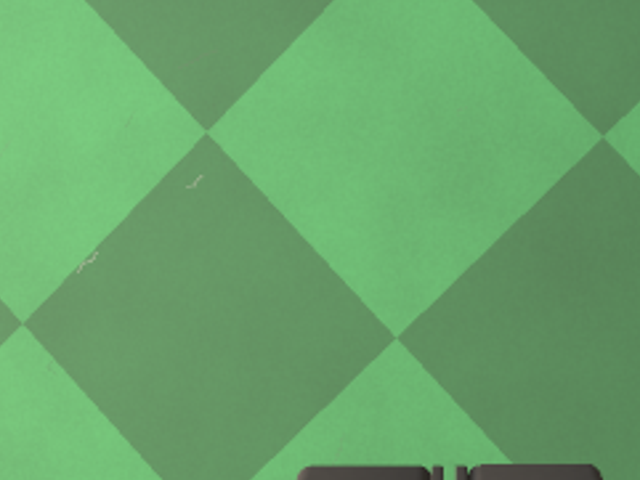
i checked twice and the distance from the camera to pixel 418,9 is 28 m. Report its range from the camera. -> 28 m can't be right. It looks like about 28.5 cm.
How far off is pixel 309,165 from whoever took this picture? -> 29.1 cm
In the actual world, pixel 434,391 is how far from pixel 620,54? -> 6.4 cm
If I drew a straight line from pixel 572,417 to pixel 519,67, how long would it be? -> 5.9 cm
